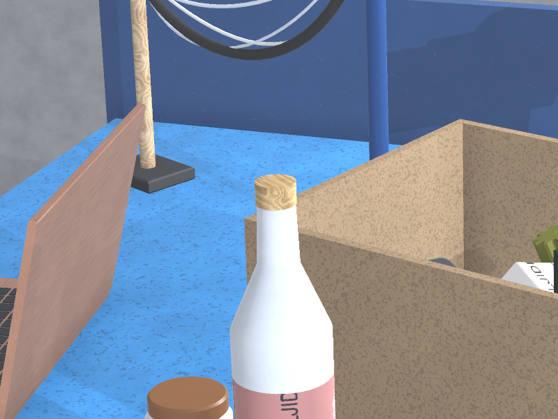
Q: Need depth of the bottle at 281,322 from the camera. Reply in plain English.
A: About 1.58 m.
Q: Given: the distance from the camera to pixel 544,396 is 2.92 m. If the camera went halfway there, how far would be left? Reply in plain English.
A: That comes to 1.46 m.
